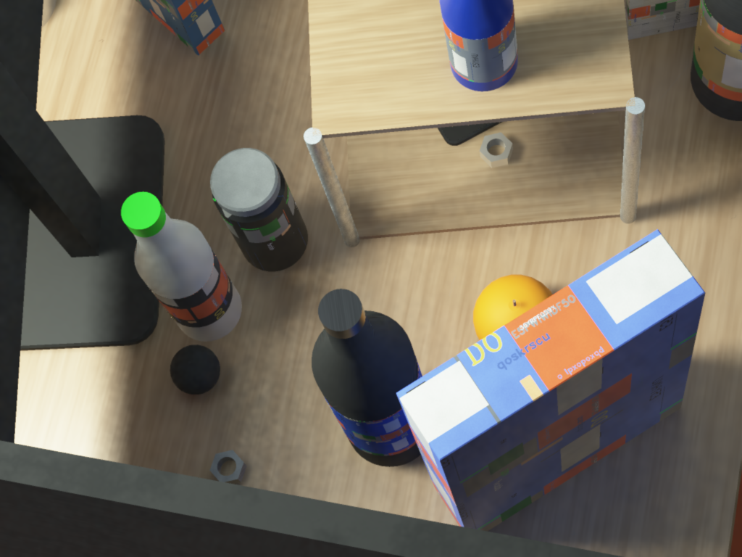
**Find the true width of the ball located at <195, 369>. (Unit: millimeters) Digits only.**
41

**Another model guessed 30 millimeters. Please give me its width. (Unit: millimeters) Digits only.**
41

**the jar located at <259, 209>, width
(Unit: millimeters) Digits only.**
59

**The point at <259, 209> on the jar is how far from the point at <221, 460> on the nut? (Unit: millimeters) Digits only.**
223

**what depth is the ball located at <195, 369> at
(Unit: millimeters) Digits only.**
1356

